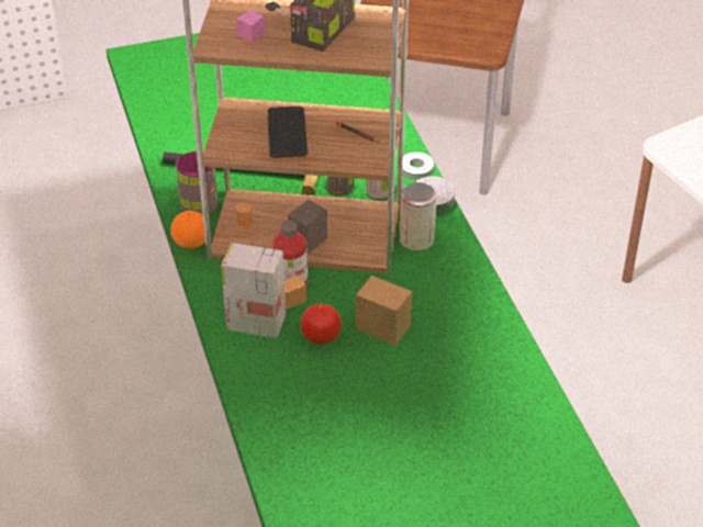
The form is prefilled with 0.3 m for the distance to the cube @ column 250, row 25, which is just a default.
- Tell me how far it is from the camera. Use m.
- 2.4 m
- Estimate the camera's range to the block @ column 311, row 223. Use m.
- 2.7 m
